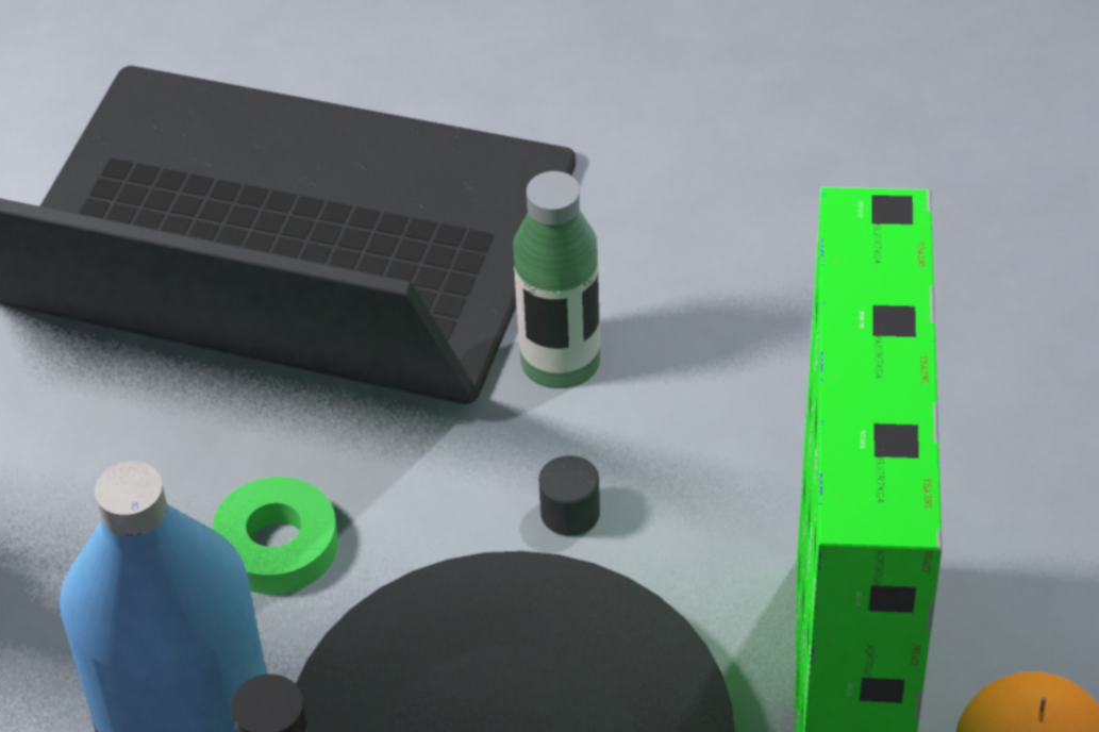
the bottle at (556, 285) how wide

0.05 meters wide.

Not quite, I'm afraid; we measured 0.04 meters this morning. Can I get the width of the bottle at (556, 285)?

0.04 meters

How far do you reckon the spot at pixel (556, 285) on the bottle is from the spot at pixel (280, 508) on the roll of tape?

Straight line: 0.17 meters.

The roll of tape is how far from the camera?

That's 1.29 meters.

